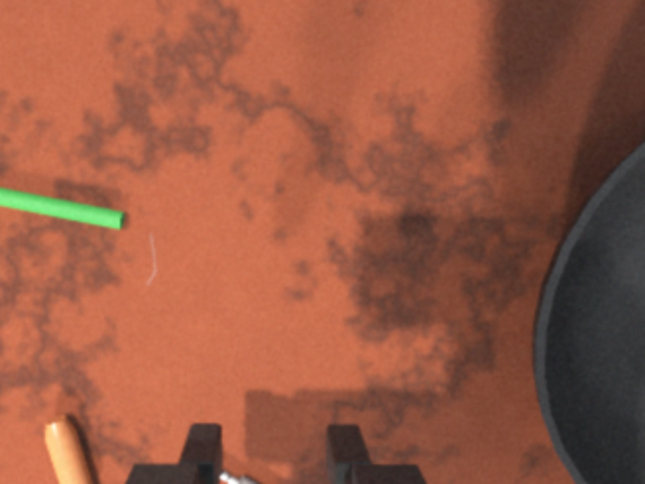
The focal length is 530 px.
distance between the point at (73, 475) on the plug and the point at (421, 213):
7 inches
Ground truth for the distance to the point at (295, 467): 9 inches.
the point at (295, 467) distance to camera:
9 inches
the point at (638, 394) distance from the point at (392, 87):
6 inches
